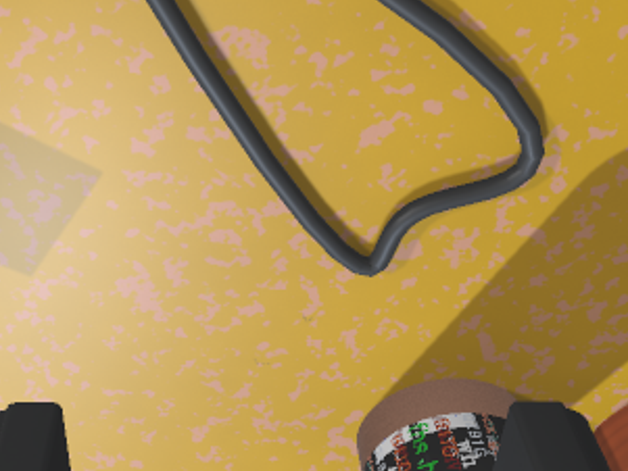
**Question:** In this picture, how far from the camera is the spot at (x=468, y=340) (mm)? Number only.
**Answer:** 299

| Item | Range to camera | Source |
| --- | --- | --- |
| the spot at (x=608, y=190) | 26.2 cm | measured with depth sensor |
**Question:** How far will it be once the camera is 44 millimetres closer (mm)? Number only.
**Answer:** 218

